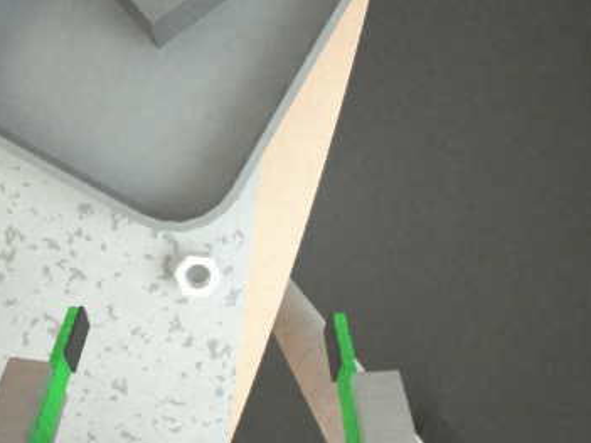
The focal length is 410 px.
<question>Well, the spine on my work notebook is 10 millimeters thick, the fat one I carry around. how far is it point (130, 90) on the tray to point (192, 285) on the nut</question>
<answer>Roughly 131 millimeters</answer>
